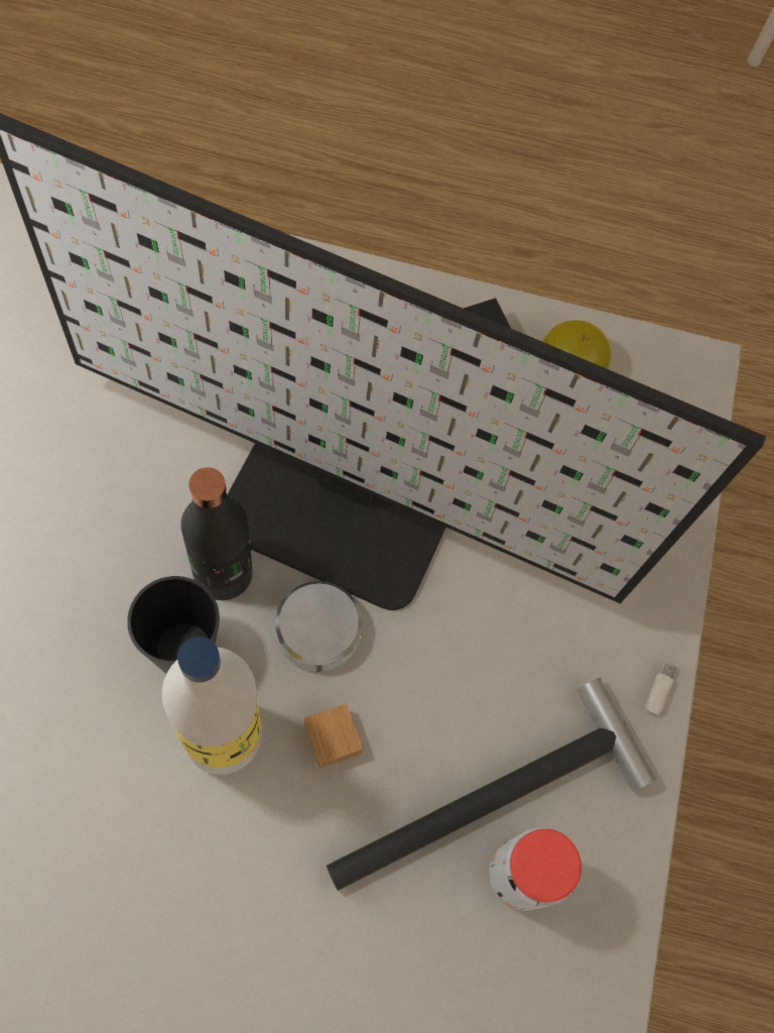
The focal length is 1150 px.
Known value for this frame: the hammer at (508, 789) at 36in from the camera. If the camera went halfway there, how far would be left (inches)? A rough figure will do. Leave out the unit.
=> 18
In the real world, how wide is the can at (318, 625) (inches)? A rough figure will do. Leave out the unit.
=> 3
